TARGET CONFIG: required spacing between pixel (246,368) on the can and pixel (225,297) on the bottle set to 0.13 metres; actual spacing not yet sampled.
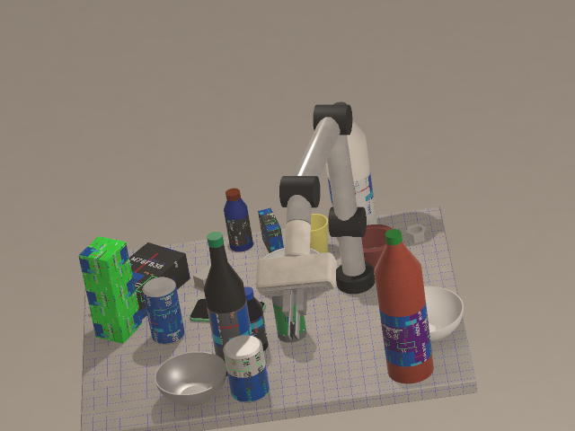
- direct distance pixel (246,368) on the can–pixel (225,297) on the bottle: 0.14 metres.
